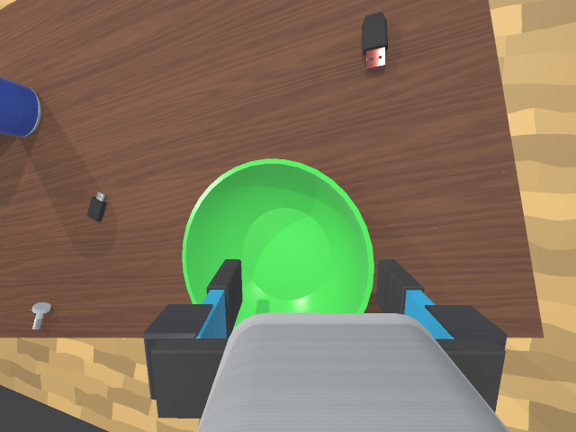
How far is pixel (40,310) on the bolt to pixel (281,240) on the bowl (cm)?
26.6cm
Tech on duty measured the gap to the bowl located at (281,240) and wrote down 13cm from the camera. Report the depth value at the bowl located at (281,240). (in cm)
13cm
